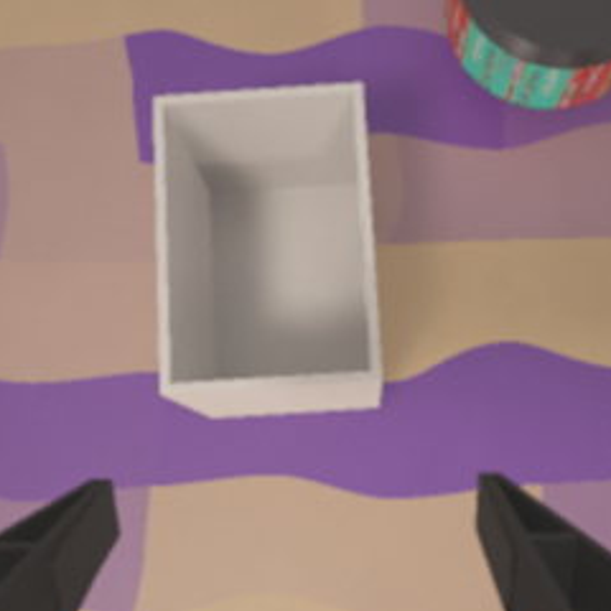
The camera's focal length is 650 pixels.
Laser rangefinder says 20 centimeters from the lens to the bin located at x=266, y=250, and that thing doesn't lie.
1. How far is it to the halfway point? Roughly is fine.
10 centimeters
